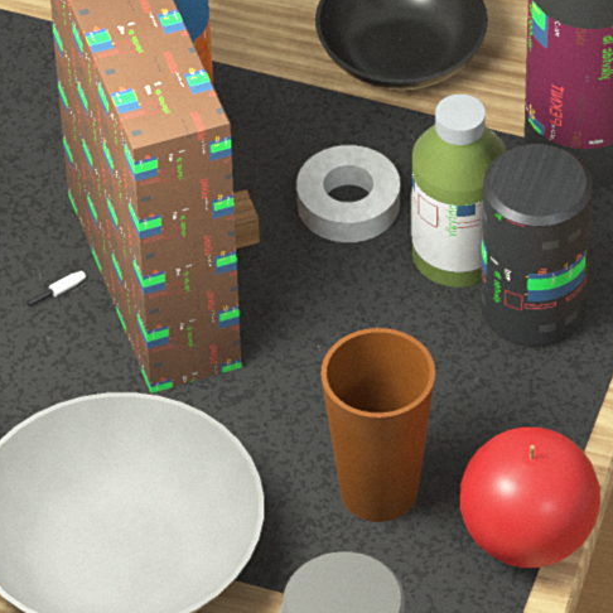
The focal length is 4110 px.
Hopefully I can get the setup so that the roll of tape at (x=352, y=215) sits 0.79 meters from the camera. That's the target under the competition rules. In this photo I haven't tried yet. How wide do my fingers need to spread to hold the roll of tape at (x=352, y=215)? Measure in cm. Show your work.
Distance ≈ 260.4 cm
Endpoints: (298, 193), (399, 193)
Span in the image = 399 − 298 = 101 px
True span = distance × span in the image / focal length = 260.4 × 101 / 4110 = 6.4 cm
